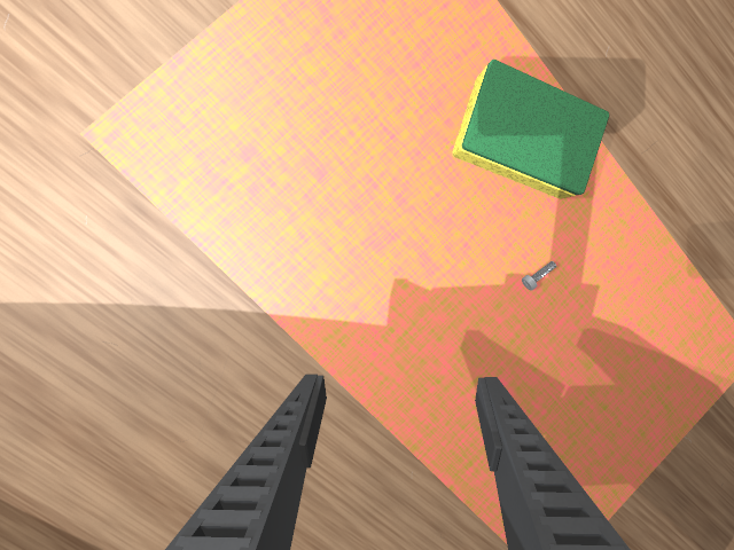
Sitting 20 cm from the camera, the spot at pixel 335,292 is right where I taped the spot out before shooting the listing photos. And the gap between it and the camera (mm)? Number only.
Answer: 200
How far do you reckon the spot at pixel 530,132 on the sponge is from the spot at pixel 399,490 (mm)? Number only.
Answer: 212
